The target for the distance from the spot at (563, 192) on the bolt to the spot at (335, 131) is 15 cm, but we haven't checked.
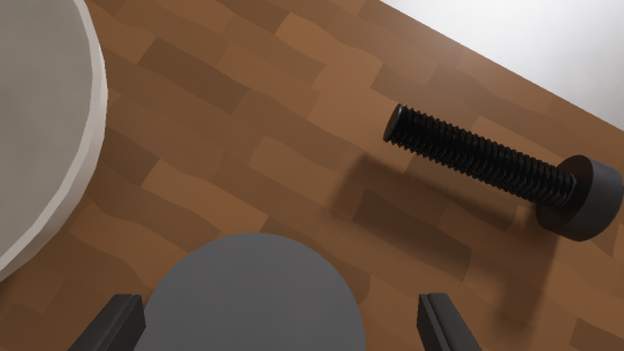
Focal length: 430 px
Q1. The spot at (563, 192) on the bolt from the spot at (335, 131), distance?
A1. 10.8 cm

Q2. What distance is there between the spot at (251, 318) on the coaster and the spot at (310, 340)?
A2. 2.7 cm

